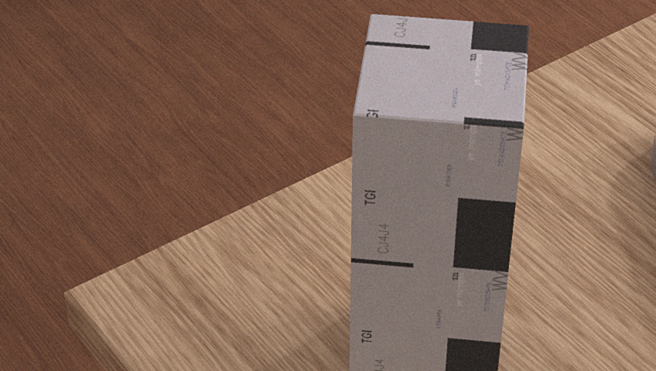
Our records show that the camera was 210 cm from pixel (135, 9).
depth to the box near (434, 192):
68 cm
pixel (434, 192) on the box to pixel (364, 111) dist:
5 cm
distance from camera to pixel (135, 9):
210 cm
